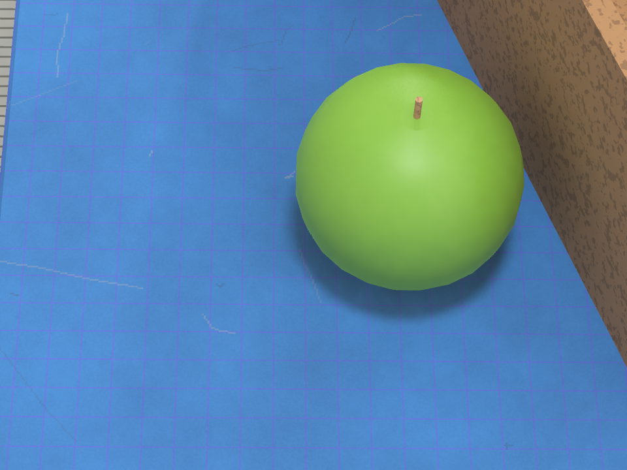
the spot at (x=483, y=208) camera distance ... 27 in
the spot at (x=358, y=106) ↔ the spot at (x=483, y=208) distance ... 2 in
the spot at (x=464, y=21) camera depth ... 31 in
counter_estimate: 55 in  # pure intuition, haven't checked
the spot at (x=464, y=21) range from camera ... 31 in
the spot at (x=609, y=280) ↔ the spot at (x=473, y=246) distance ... 2 in
